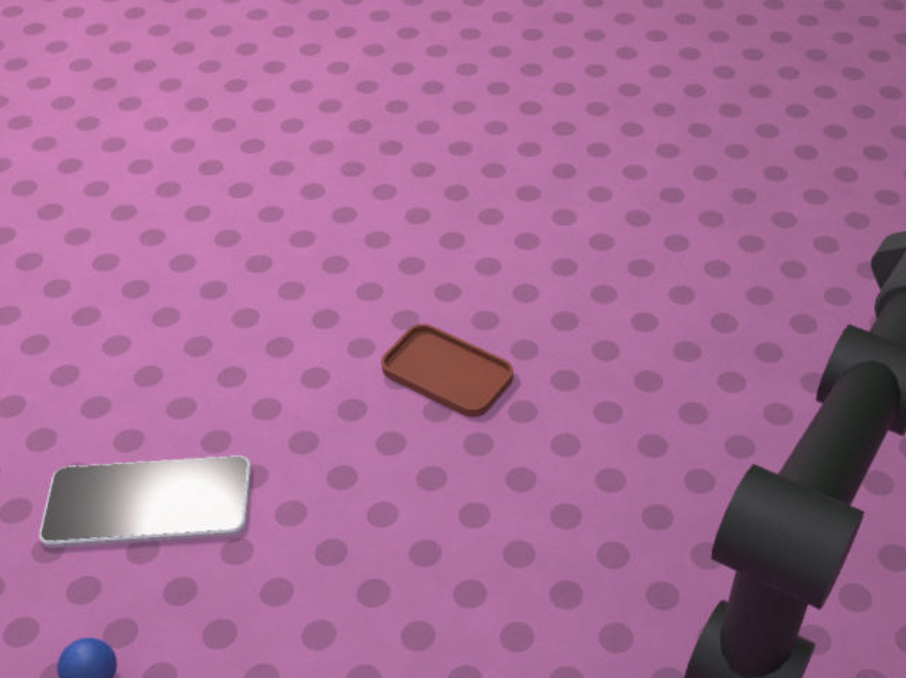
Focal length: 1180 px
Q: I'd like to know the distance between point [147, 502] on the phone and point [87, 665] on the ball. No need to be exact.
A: 6 in
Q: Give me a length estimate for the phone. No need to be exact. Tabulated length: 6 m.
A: It looks closer to 6 in, so I'd double-check that 6 m.
